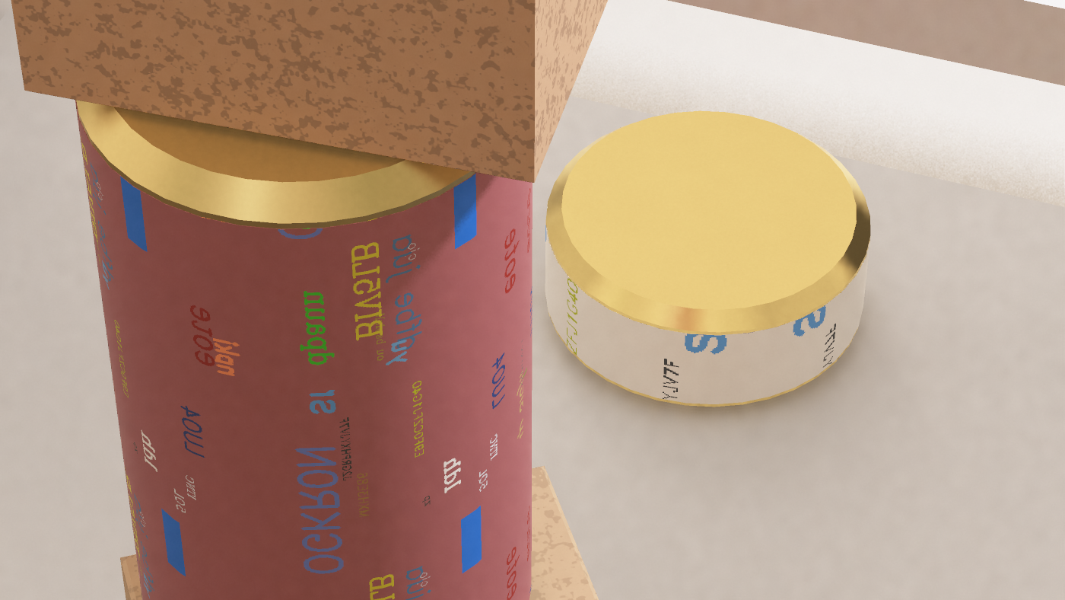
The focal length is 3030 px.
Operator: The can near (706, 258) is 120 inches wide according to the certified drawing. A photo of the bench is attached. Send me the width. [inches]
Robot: That 120 inches doesn't fit this picture. I'd estimate 3.3 inches.
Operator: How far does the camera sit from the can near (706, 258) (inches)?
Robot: It's about 30.6 inches away.
